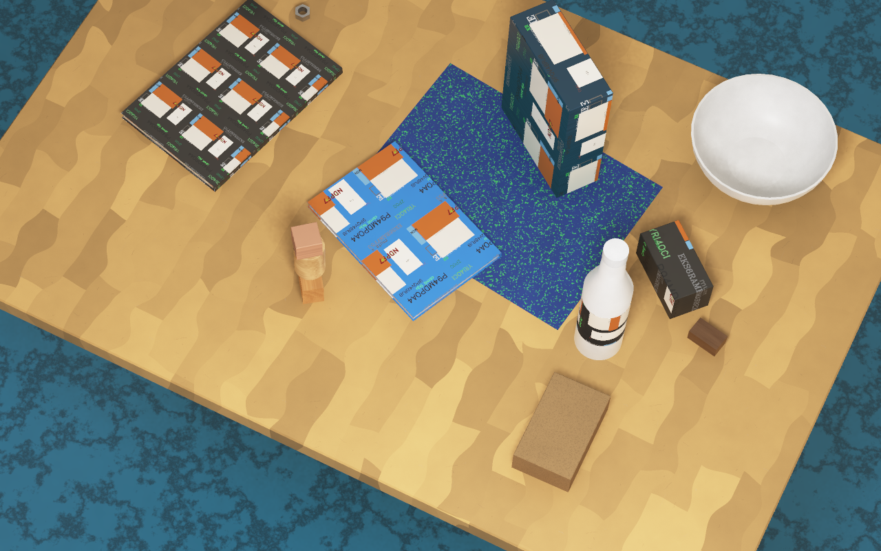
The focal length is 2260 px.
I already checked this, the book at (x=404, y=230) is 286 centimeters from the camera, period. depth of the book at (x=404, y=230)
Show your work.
Distance from the camera ~ 286.0 cm (your figure)
Answer: 286.0 cm
